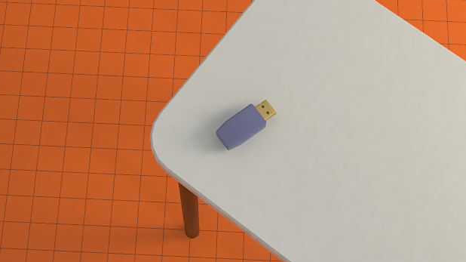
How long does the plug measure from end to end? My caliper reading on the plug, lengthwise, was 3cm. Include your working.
Physical size = 3.0 cm, as given
So the length is 3.0 cm.
